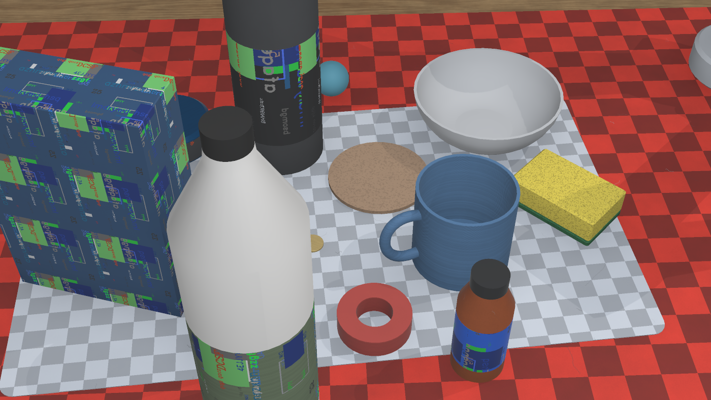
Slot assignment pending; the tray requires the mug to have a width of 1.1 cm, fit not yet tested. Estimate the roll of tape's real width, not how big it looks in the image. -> about 6.4 cm
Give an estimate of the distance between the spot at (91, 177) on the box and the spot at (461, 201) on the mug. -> about 34.7 cm
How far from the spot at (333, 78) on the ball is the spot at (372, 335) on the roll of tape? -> about 34.4 cm
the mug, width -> about 10 cm
